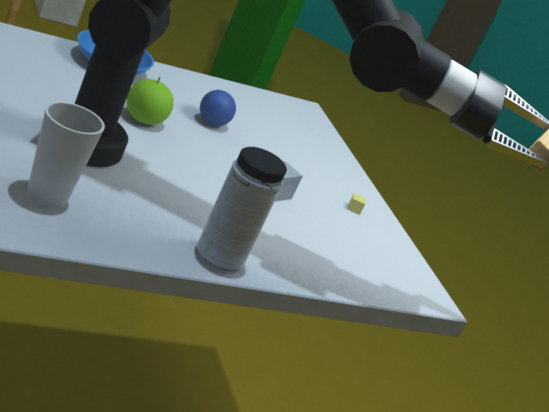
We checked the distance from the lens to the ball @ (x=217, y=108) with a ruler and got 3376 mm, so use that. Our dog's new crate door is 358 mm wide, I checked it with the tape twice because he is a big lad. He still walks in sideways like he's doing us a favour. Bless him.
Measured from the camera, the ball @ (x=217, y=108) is 3376 mm away.
